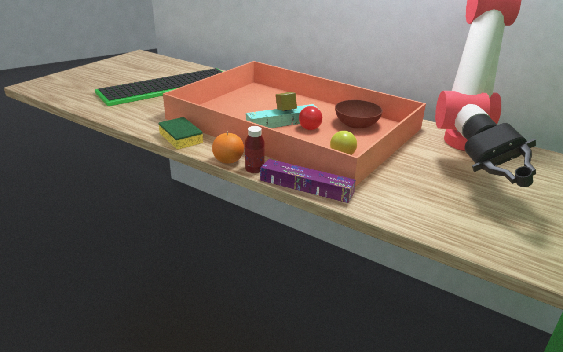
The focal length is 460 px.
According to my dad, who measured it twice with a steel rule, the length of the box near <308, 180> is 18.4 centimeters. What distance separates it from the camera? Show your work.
Physical span = 18.4 cm (given)
Opposite edges: (260, 168), (354, 191)
Span in the image = sqrt((354 - 260)^2 + (191 - 168)^2) = 97 px
Distance from the camera = focal length * physical span / span in the image = 460 * 18.4 / 97 = 87.3 cm
